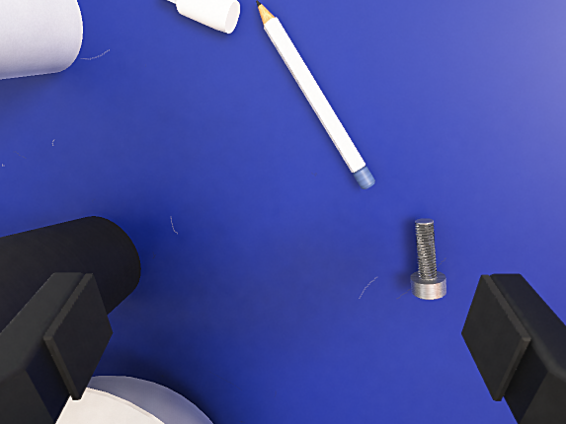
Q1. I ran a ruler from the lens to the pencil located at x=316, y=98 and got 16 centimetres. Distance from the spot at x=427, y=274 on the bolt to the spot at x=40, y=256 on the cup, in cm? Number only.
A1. 16.7

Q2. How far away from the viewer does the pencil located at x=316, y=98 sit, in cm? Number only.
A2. 16

